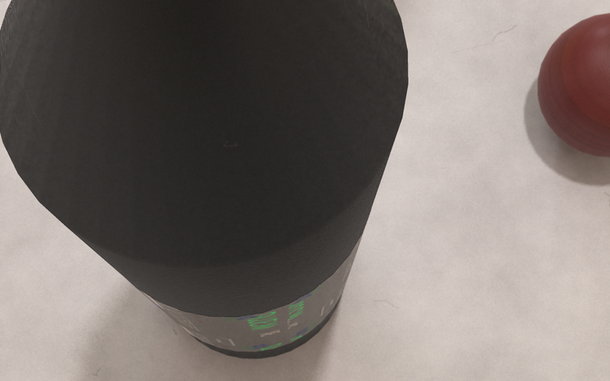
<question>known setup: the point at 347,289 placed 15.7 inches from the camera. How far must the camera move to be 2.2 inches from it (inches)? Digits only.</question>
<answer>13.5</answer>
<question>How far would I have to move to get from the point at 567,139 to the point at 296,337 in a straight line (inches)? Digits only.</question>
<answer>6.2</answer>
